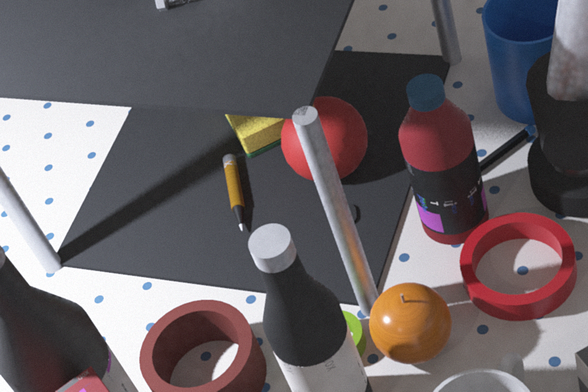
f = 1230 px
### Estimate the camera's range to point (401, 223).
Around 44.1 inches

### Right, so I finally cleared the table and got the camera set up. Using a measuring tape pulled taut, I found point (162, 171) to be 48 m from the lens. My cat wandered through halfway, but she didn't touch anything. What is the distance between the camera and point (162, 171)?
That 48 m doesn't fit this picture. I'd estimate 48.4 inches.

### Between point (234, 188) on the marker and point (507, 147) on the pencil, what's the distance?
Around 10.2 inches

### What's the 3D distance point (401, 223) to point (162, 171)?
Around 10.2 inches

